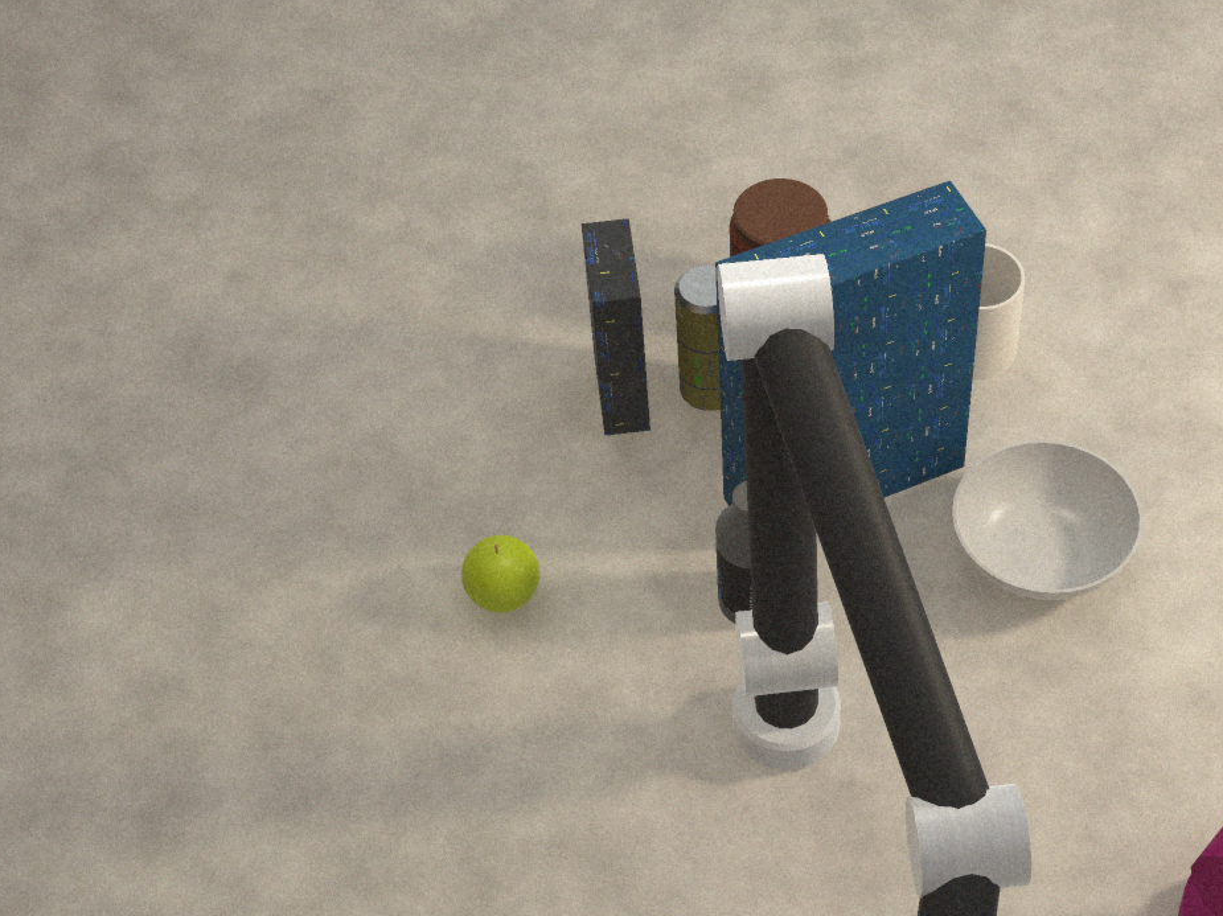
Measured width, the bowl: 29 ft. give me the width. I think there's been a mix-up: it looks like 0.5 ft, not 29 ft.
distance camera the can around 6.4 ft
